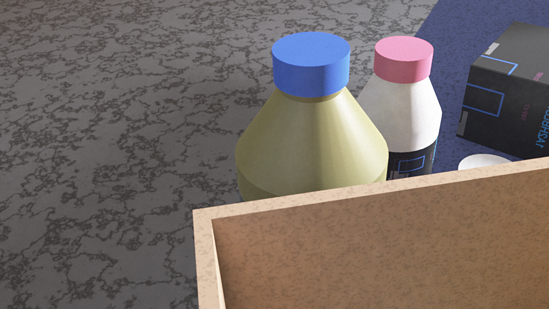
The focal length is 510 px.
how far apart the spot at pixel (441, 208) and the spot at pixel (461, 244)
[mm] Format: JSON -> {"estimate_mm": 26}
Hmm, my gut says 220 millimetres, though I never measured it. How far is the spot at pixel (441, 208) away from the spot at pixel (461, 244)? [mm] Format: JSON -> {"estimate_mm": 26}
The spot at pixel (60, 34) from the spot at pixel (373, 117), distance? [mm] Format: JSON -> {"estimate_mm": 2306}
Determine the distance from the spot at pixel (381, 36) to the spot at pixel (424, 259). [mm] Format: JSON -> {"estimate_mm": 2022}
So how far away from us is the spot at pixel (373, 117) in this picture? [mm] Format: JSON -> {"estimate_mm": 278}
